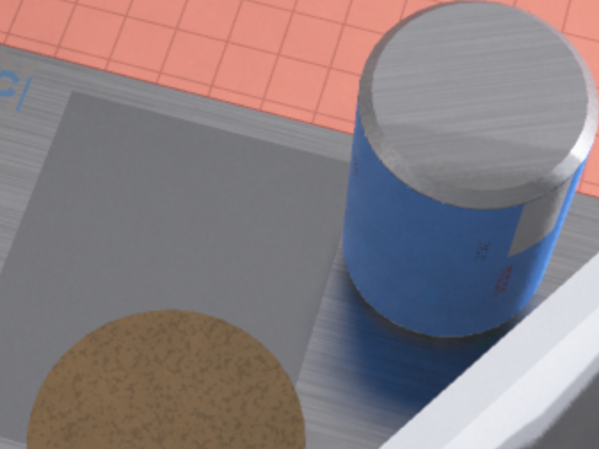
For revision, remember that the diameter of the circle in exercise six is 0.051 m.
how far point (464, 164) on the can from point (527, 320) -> Roughly 0.146 m.
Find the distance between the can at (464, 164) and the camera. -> Its depth is about 0.51 m.
